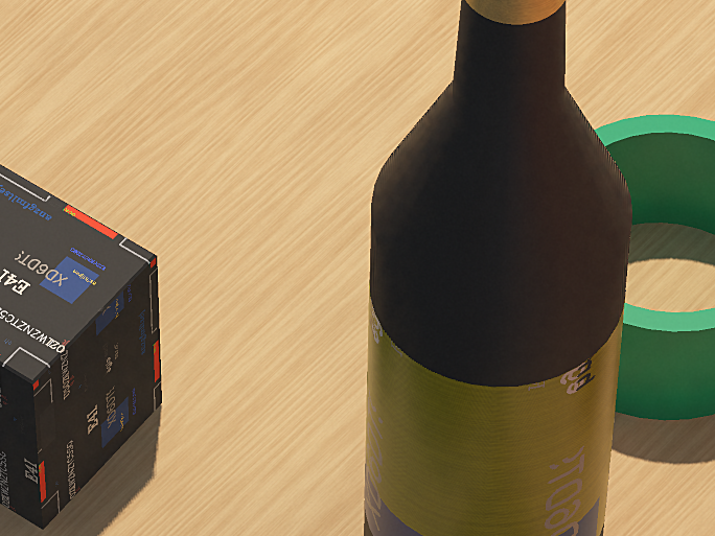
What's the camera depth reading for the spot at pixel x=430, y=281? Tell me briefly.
Estimated at 1.35 metres.

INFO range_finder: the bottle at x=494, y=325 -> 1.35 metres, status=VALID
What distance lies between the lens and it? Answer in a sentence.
It's 1.35 metres, as stated.

